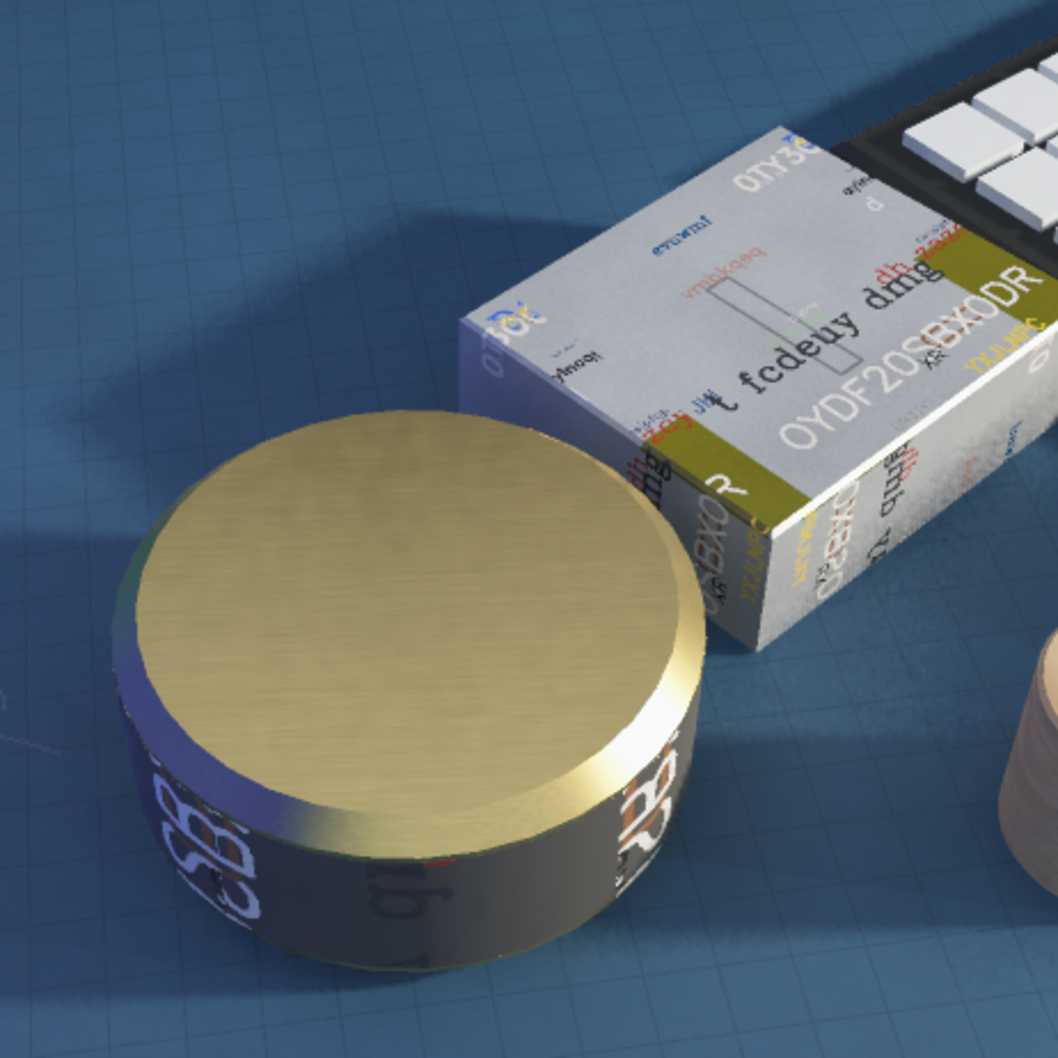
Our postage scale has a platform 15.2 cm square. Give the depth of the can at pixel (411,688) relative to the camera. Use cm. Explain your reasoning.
Actual size ≈ 8.0 cm
Opposite edges: (117, 690), (699, 690)
Size in the image = 699 − 117 = 582 px
Focal length ≈ 2080 px
Distance = focal length × actual size ÷ size in the image = 2080 × 8.0 ÷ 582 = 28.6 cm
